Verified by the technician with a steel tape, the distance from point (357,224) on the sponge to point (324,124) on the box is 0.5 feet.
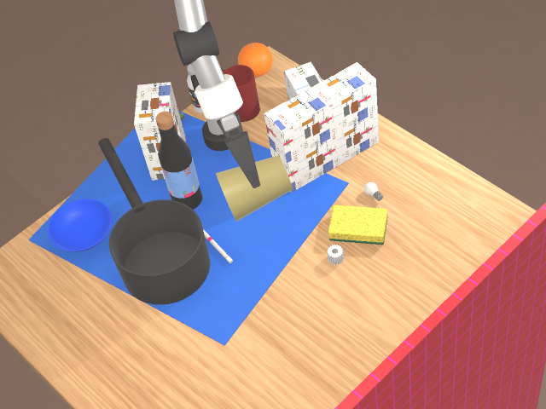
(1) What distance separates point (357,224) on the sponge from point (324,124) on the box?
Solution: 0.5 feet
